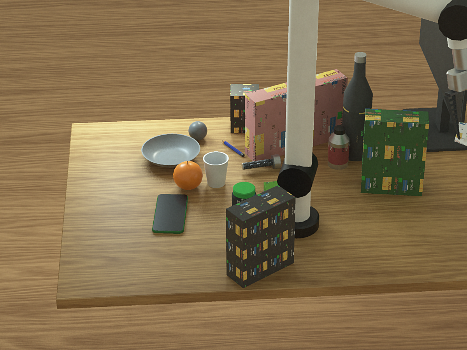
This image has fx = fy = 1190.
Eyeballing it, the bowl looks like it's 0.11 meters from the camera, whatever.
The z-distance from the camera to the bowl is 3.24 meters.
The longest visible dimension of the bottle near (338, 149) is 0.12 meters.
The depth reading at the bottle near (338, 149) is 3.12 meters.
